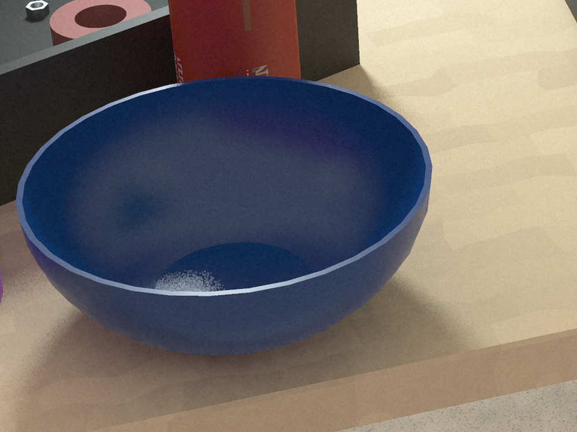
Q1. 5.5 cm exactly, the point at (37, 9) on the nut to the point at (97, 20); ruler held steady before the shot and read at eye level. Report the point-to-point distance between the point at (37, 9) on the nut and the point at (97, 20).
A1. 5.5 cm

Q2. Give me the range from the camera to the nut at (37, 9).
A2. roughly 118.7 cm

